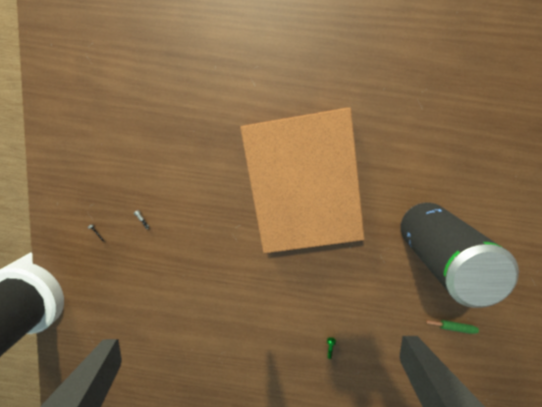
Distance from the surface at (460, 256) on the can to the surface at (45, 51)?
Approximately 0.438 m.

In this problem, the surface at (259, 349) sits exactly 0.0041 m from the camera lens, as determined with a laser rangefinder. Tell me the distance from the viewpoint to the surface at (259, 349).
About 0.457 m, going by the photo. Is 0.0041 m a typo?

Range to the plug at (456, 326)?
Roughly 0.423 m.

